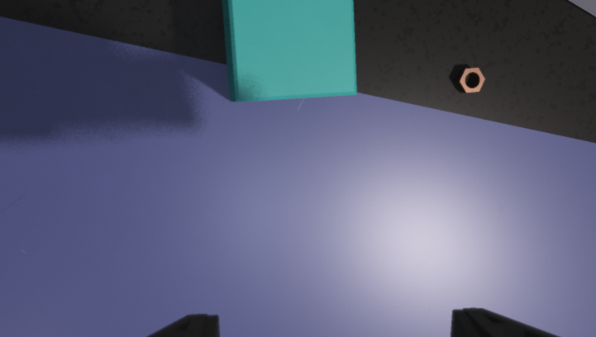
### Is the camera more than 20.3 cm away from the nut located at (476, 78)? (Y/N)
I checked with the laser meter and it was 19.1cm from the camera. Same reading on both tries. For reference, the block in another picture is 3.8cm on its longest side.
N

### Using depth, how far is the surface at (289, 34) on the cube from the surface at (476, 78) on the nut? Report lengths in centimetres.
8.5 cm

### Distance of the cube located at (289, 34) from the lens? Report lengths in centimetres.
That's 14.2 cm.

